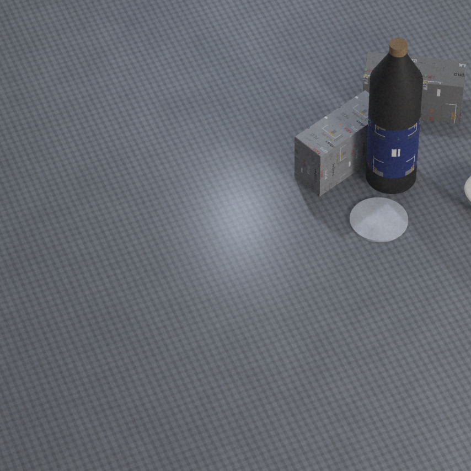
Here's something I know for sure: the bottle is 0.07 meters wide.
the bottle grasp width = 0.07 meters.
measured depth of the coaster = 2.89 meters.
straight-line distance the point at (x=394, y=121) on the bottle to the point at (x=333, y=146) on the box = 0.1 meters.
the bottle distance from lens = 2.82 meters.
